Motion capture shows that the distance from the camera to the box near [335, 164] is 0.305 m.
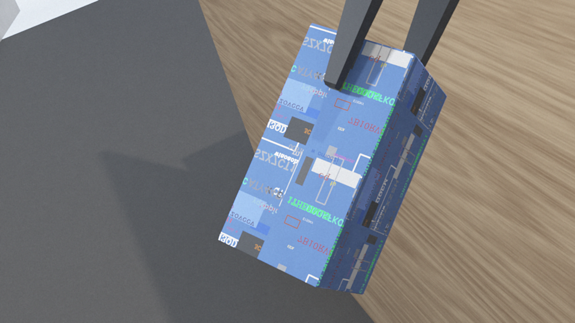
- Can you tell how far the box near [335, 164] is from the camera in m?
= 0.305
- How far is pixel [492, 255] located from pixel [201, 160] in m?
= 1.463
